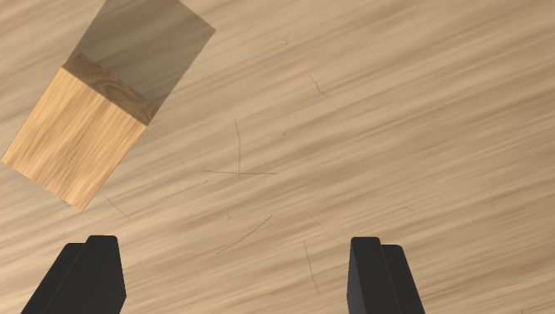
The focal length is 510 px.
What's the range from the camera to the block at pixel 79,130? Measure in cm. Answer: 24.4 centimeters.
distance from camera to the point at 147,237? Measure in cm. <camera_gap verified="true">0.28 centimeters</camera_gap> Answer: I think there's been a mix-up: it looks like 30.1 centimeters, not 0.28 centimeters.
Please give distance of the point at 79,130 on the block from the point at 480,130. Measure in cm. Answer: 20.3 centimeters.
